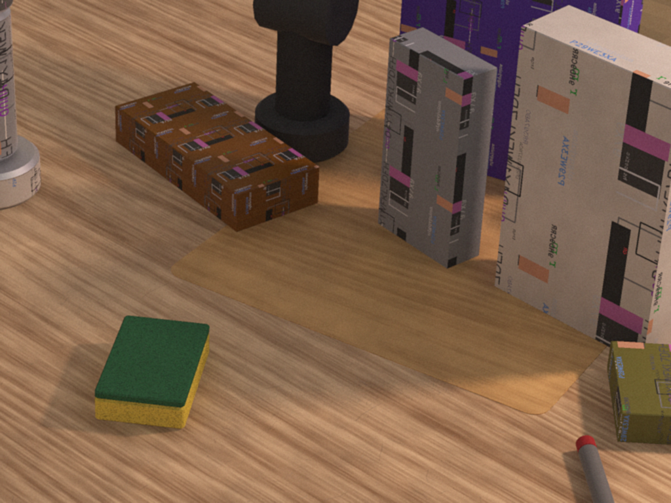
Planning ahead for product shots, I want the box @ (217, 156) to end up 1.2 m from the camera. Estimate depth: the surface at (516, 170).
Somewhere near 1.47 m.
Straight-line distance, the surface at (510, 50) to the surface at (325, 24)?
It's about 0.16 m.
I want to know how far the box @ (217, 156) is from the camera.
It's about 1.62 m away.
